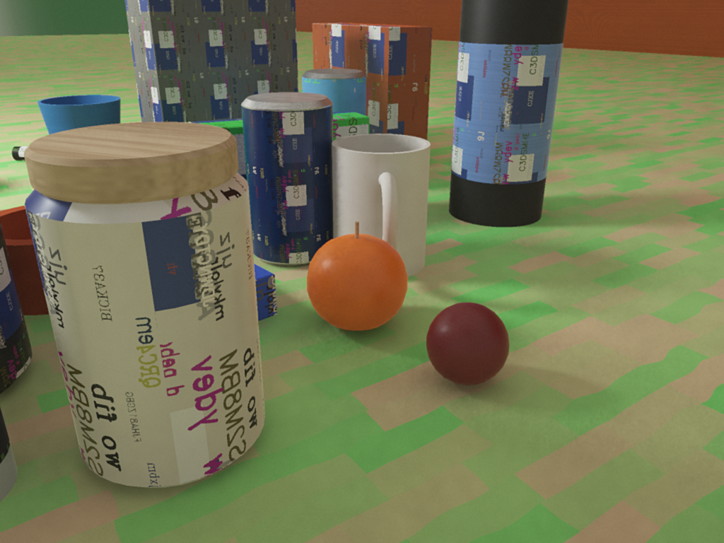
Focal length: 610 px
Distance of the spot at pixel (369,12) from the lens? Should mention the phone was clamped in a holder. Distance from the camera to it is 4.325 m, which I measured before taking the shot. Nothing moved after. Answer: 4.325 m
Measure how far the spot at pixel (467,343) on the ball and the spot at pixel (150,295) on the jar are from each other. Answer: about 0.153 m
